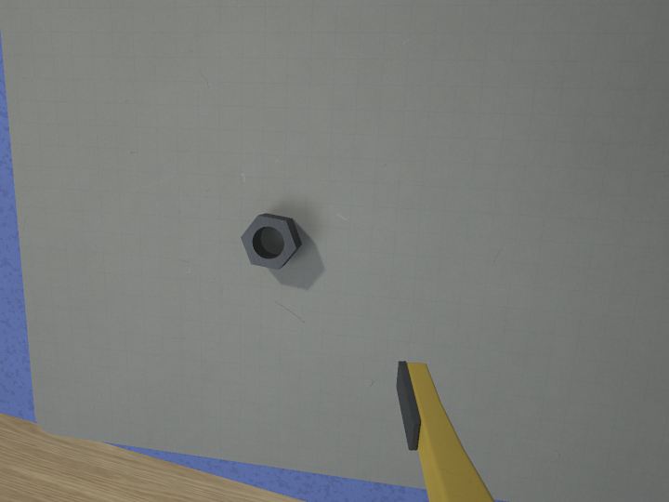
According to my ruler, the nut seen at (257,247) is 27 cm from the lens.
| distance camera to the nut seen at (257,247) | 27 cm |
